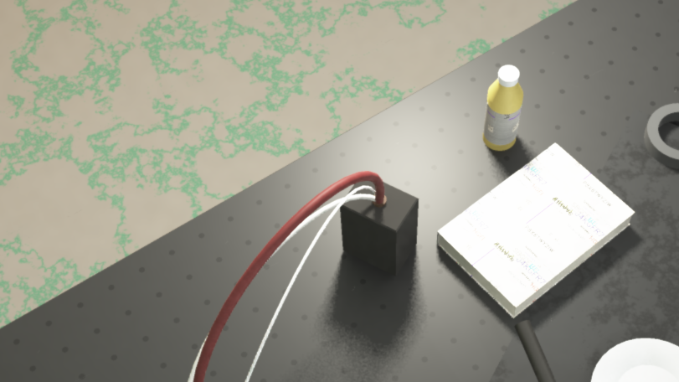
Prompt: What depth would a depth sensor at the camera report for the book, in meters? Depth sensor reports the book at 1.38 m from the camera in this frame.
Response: 1.38 m.

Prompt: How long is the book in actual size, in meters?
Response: Roughly 0.21 m.

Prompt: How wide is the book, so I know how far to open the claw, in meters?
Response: Roughly 0.15 m.

